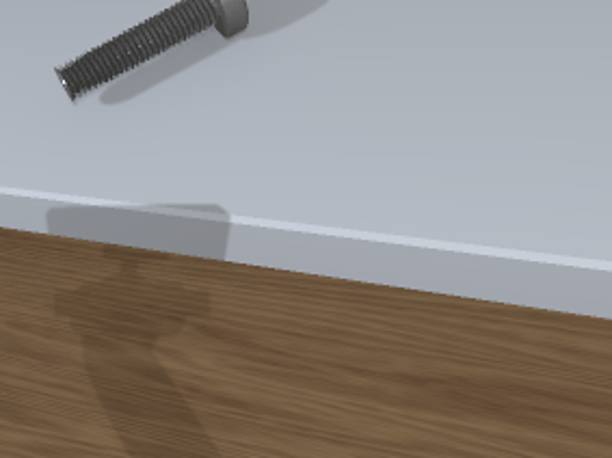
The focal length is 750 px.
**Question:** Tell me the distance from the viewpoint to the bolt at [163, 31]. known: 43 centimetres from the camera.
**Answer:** 43 centimetres

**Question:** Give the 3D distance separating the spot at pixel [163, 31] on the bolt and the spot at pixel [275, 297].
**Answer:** 134 centimetres

